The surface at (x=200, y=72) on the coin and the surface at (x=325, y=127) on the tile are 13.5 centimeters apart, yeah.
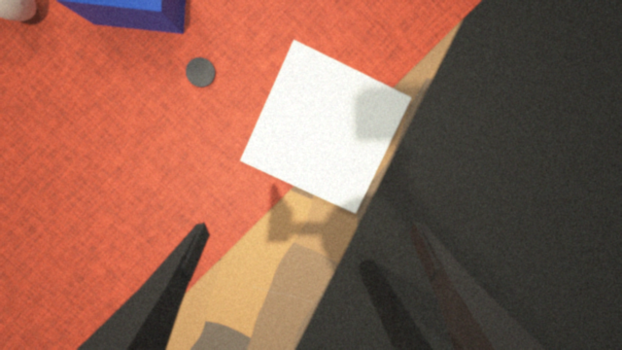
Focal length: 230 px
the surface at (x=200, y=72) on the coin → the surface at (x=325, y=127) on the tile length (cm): 13.5
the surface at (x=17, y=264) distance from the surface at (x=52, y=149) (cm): 13
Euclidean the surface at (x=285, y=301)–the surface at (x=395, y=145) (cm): 20.5
